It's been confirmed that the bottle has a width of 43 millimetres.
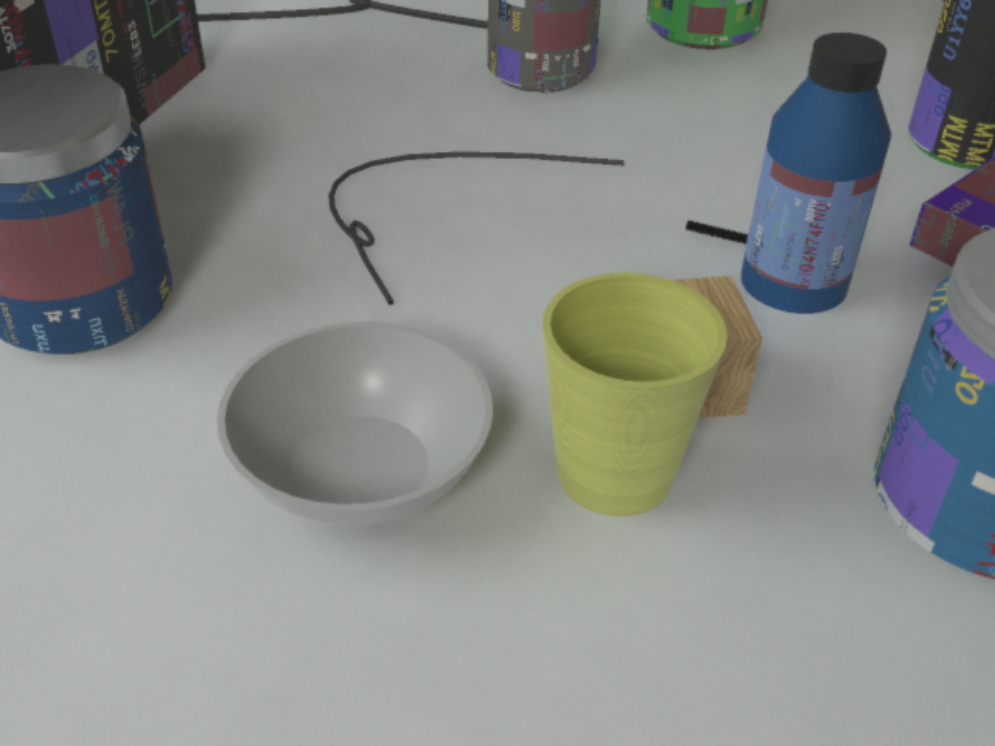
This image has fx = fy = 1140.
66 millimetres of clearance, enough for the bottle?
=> yes
